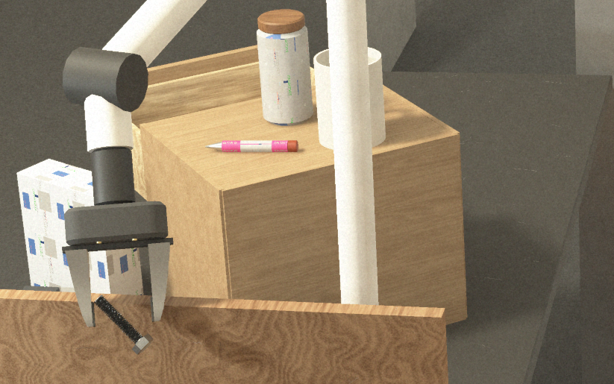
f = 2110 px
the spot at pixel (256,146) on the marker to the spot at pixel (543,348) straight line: 1.6m
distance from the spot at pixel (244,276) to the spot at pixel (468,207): 0.61m
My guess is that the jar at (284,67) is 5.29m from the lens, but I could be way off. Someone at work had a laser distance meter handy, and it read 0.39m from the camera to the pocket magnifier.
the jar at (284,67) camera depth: 2.74m
